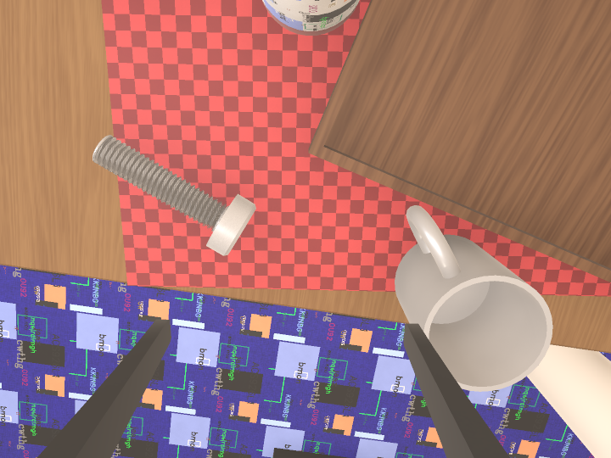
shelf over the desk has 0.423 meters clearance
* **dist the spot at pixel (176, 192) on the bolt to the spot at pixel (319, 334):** 0.927 meters
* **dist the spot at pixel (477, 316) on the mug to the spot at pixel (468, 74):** 0.159 meters
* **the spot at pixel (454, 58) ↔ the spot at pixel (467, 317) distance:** 0.172 meters
